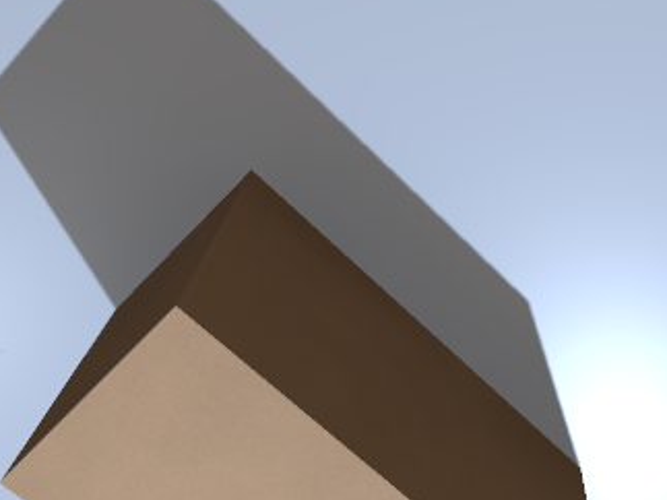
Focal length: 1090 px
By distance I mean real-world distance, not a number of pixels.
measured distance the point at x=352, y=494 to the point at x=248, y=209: 0.076 m
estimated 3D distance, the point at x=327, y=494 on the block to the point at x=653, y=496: 0.129 m
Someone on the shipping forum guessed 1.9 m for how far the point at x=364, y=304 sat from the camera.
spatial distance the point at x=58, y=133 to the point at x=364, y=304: 0.085 m
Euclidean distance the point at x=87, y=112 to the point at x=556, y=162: 0.115 m
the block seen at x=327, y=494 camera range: 0.213 m
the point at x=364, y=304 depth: 0.267 m
